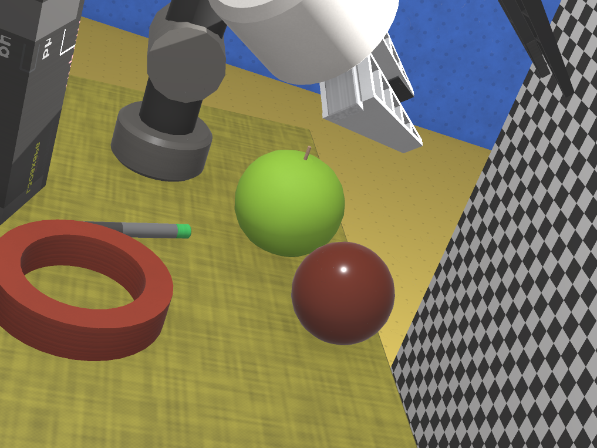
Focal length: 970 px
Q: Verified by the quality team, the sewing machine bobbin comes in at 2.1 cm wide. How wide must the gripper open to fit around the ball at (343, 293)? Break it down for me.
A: Depth ≈ 61.2 cm
Opposite edges: (291, 293), (394, 293)
Apparent size = 394 − 291 = 103 px
Actual size = depth × apparent size ÷ focal length = 61.2 × 103 ÷ 970 = 6.5 cm
